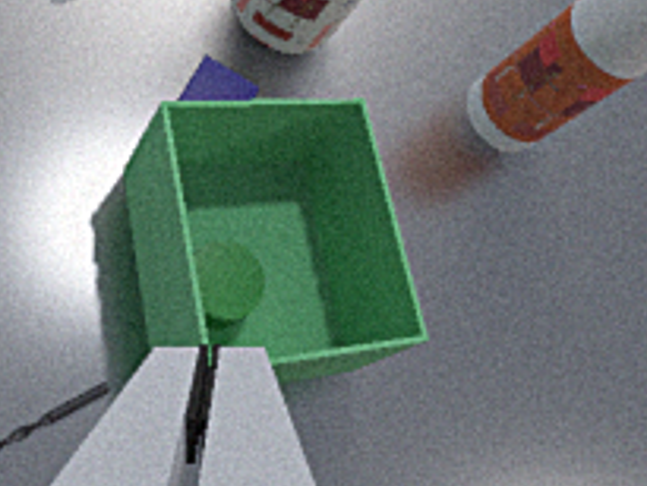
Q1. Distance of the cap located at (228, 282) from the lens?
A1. About 39.8 cm.

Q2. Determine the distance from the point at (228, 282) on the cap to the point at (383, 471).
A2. ~12 cm

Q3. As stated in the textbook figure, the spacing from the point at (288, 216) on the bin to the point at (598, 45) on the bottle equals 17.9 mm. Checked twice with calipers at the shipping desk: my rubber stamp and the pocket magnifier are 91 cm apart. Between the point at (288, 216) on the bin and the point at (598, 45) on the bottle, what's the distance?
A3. Roughly 17.9 cm. The 17.9 mm figure must have the wrong number or unit.

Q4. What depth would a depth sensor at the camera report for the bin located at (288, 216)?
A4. Approximately 44.8 cm.

